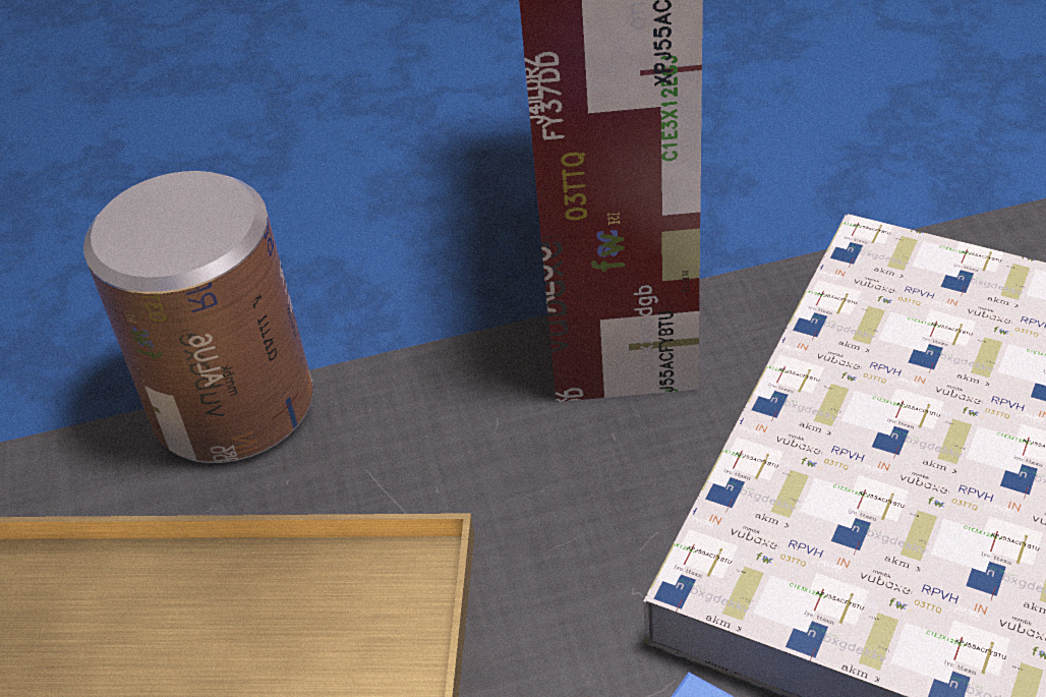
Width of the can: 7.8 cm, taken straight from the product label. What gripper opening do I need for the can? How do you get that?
True size ≈ 7.8 cm (as stated)
No estimate is needed, so the answer is 7.8 cm.
